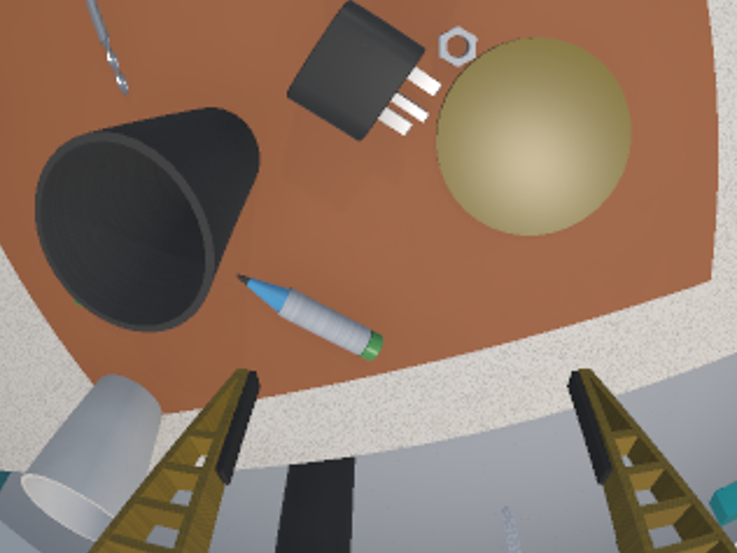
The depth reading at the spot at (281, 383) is 0.29 meters.
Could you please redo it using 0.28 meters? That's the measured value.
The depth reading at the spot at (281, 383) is 0.28 meters.
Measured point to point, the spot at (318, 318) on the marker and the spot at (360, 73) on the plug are 0.13 meters apart.
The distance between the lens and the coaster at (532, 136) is 0.19 meters.
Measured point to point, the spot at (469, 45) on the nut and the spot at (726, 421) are 2.3 meters apart.
